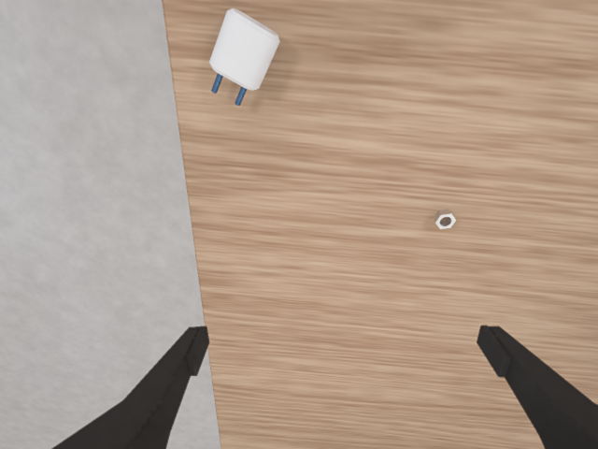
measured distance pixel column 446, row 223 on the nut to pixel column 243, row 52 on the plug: 22.9 centimeters
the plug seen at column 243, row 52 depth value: 22.8 centimeters
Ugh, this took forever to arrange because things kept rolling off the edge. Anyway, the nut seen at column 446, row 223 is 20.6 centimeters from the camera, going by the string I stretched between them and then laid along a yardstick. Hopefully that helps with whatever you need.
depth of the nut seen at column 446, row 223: 20.6 centimeters
